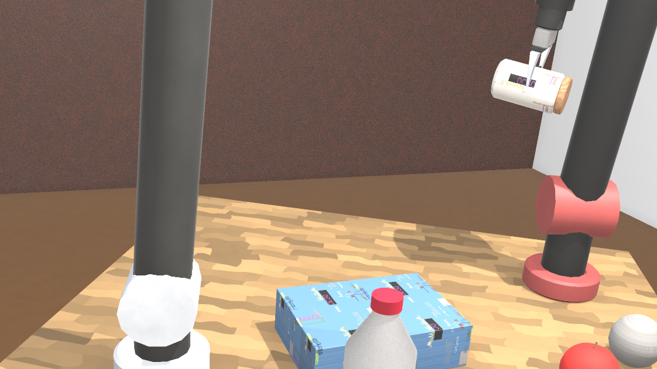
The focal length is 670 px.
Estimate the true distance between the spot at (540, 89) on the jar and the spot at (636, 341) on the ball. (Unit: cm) 61.5cm
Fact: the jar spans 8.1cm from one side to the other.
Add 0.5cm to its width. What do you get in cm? 8.6cm
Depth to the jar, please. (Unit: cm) 133cm
